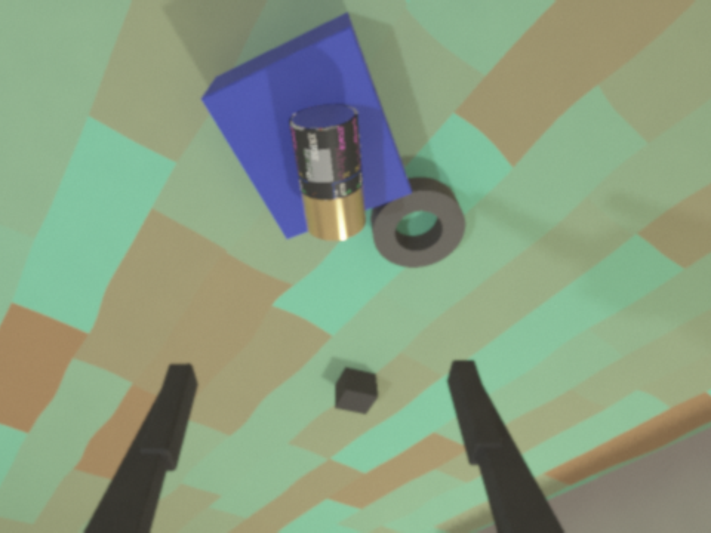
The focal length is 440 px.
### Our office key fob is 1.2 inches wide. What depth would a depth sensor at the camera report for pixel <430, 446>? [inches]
About 19.9 inches.

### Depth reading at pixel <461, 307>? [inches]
About 14.6 inches.

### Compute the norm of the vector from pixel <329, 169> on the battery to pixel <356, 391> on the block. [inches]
About 9.6 inches.

